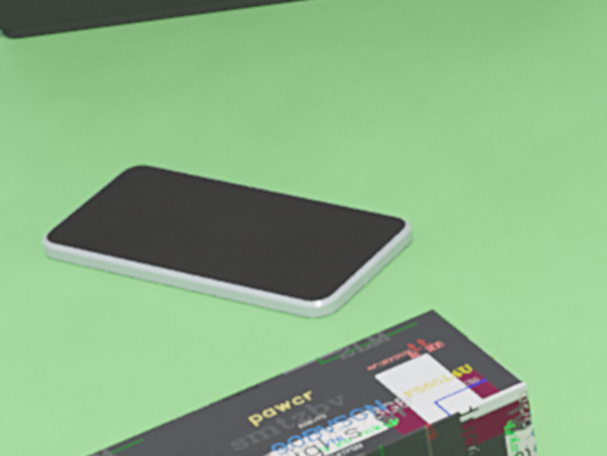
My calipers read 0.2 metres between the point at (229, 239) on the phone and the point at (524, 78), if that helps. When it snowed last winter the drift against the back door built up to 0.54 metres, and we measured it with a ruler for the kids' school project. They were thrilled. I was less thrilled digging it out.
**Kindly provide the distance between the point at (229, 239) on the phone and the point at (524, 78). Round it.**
I'll go with the given 0.2 metres.

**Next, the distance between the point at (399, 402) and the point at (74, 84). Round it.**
It comes to 0.5 metres.

